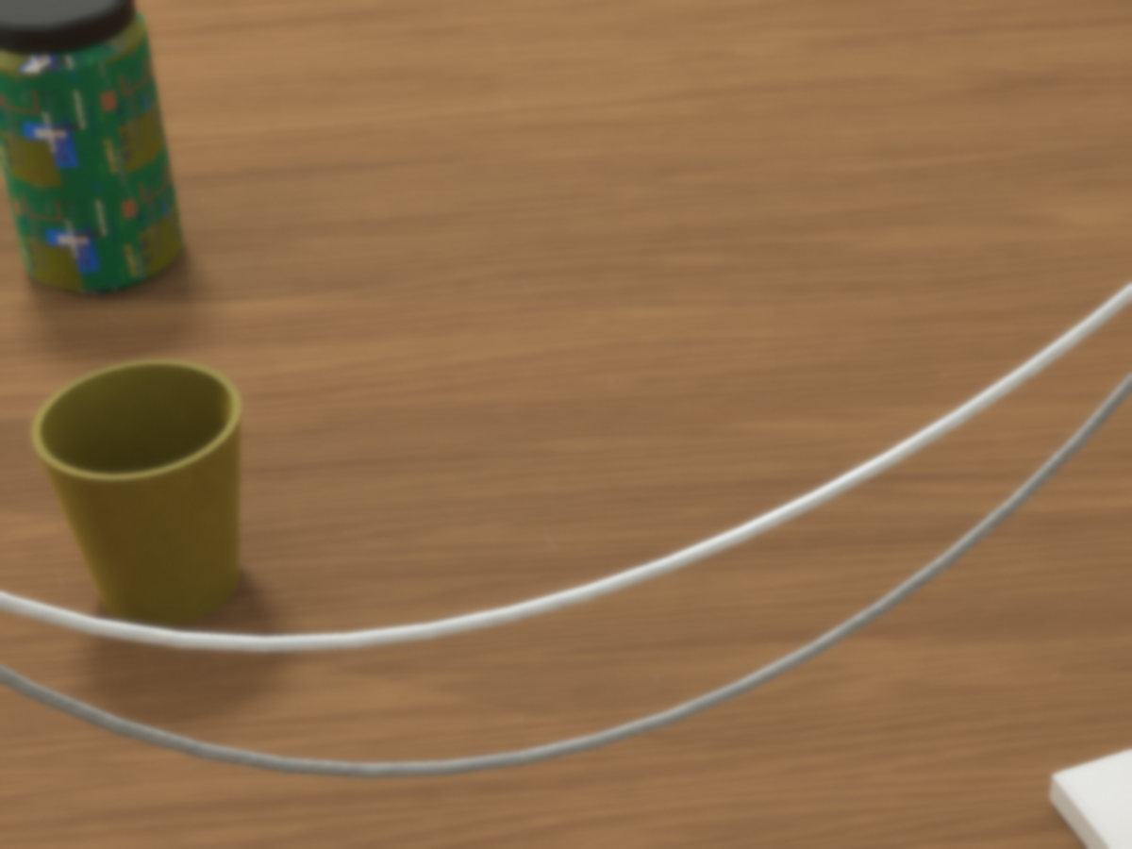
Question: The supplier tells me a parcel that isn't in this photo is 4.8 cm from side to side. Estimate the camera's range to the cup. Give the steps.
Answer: Physical size ≈ 9.9 cm
Endpoints: (113, 366), (218, 607)
Size in pixels = √((218 − 113)² + (607 − 366)²) = 263 px
Focal length ≈ 2140 px
Distance = focal length × physical size ÷ size in pixels = 2140 × 9.9 ÷ 263 = 80.6 cm
